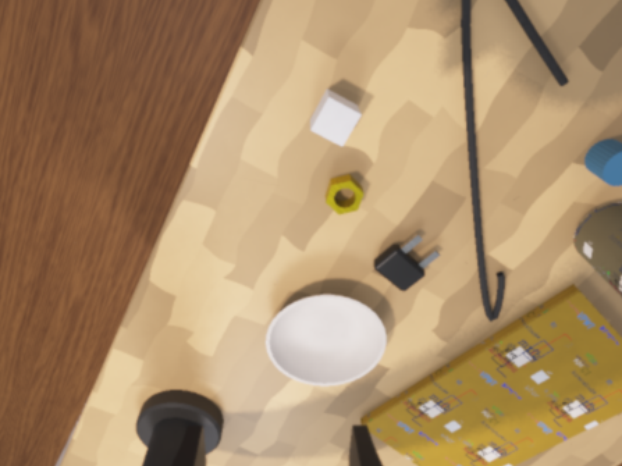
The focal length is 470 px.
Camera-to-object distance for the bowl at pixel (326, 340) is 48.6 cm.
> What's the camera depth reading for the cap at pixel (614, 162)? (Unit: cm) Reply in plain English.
The depth at the cap at pixel (614, 162) is 37.2 cm.
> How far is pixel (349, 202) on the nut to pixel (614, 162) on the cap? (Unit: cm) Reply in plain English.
The segment joining pixel (349, 202) on the nut and pixel (614, 162) on the cap has a length of 20.5 cm.
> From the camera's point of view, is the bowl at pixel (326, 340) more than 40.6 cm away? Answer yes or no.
Yes.
